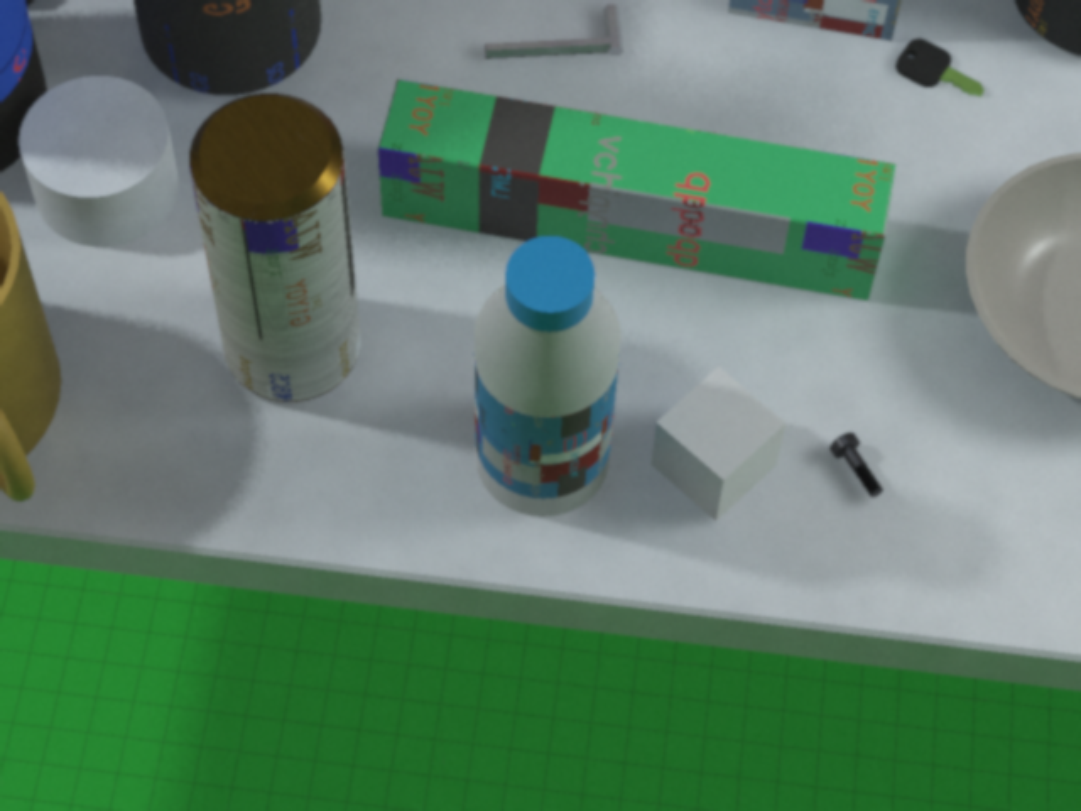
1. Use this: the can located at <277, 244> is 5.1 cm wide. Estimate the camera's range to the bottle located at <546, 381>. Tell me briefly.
82.6 cm from the camera.
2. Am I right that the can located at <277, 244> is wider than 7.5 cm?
No.
